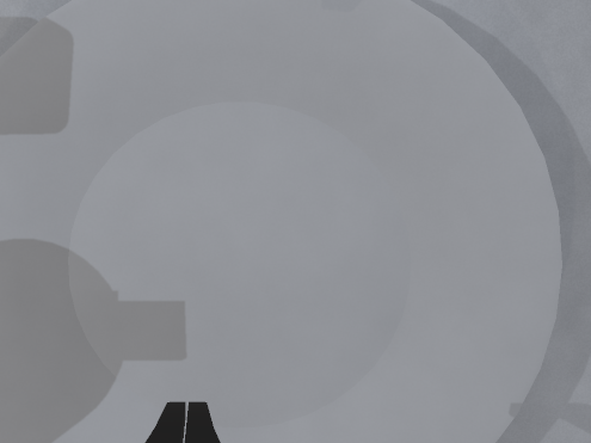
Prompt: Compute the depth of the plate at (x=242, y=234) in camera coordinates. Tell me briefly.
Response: Approximately 27.2 cm.

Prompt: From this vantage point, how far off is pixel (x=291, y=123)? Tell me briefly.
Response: About 26.3 cm from the camera.

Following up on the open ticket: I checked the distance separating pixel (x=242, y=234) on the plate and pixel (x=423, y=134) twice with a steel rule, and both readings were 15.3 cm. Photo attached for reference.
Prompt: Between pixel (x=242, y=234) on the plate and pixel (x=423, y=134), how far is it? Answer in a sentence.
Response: It comes to 15.3 cm.

